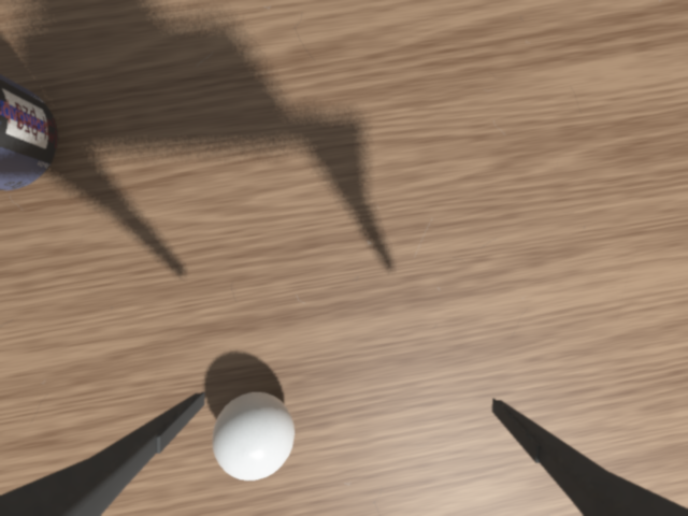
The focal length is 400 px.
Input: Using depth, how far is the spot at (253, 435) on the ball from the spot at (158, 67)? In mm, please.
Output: 187
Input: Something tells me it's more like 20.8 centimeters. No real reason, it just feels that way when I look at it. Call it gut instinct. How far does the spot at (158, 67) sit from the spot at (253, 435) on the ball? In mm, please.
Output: 187
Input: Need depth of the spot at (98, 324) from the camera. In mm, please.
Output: 203
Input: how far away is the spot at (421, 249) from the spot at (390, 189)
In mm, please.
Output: 36
